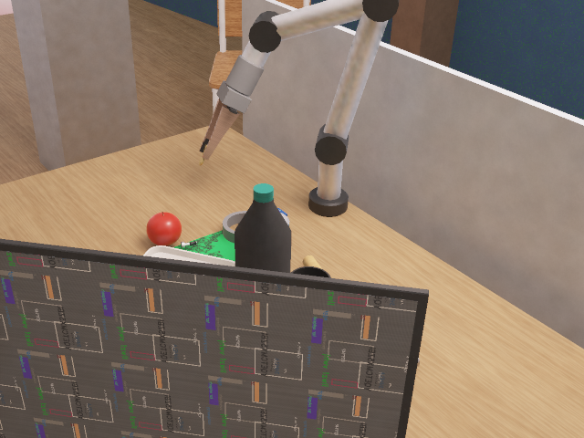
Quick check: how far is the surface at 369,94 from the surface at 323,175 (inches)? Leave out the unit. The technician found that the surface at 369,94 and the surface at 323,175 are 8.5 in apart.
8.5
